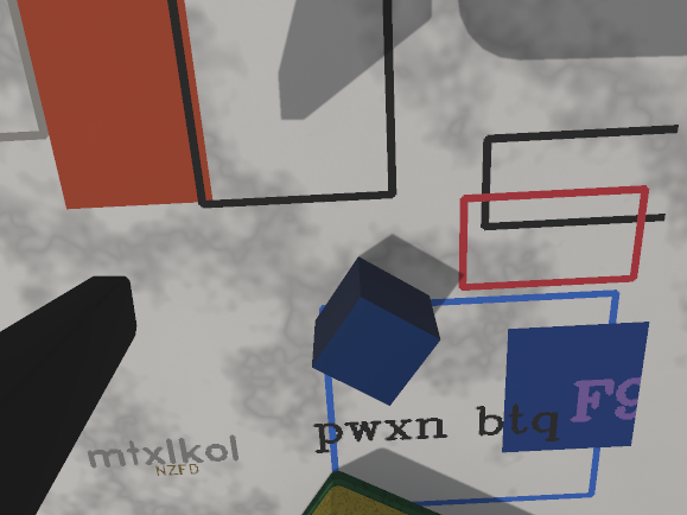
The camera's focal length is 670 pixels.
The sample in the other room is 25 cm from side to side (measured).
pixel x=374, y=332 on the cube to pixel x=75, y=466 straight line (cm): 12.3
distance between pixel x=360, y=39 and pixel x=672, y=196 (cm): 10
